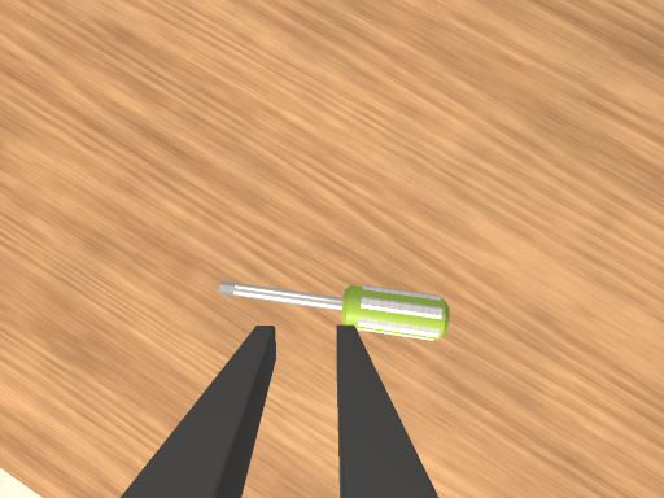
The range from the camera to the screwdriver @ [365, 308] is 0.202 metres.
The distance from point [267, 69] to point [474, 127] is 0.136 metres.
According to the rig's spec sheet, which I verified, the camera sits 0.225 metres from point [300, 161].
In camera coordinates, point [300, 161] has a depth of 0.225 metres.
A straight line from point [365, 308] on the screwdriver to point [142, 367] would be 0.149 metres long.
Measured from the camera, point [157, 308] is 0.229 metres away.
